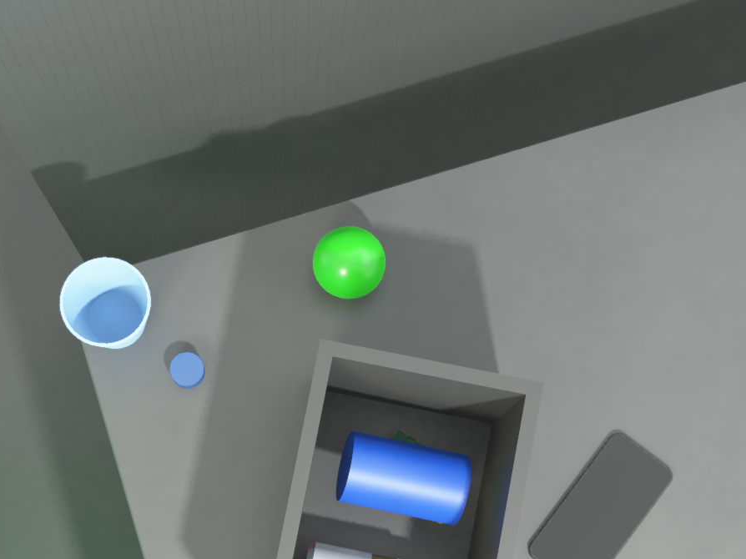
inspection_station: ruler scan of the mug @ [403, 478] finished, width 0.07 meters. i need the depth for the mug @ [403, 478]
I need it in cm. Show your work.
Physical size: about 7.0 cm (given)
Endpoints: (396, 512), (411, 444)
Size in pixels = sqrt((411 - 396)^2 + (512 - 444)^2) = 70 px
Focal length: about 1460 px
Distance from the camera = focal length * physical size / size in pixels = 1460 * 7.0 / 70 = 146.0 cm
